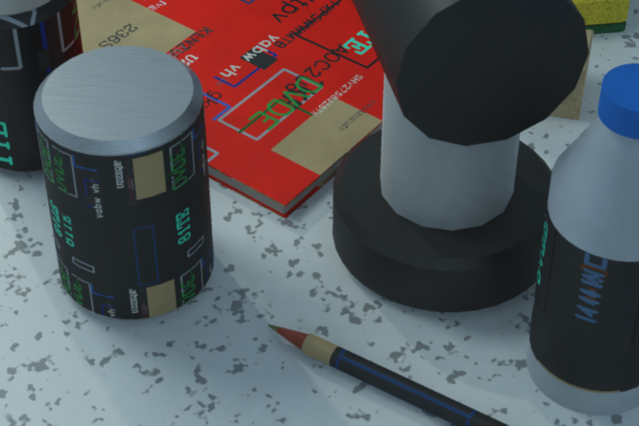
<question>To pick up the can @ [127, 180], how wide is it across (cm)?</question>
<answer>7.1 cm</answer>
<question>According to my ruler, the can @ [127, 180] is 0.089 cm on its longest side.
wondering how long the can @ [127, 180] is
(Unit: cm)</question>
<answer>It looks closer to 12.6 cm, so I'd double-check that 0.089 cm.</answer>
